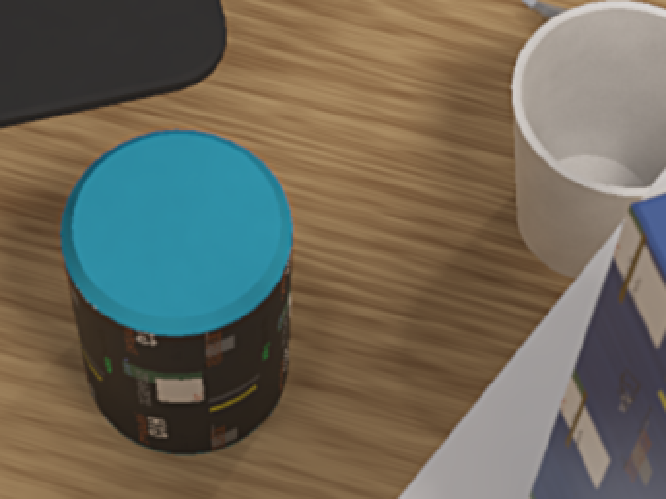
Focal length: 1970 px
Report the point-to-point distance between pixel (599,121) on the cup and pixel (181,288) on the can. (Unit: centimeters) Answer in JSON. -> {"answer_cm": 20.7}
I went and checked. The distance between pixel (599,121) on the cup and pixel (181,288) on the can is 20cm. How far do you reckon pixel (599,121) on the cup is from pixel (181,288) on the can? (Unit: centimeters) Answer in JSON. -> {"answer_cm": 20}
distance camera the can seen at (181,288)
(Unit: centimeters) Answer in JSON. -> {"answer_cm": 59.3}
